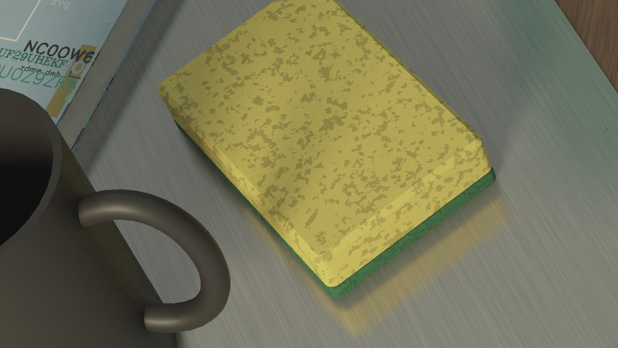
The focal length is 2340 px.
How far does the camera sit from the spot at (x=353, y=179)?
81.1 centimetres
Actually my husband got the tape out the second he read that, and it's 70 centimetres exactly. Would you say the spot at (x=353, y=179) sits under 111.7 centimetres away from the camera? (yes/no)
yes
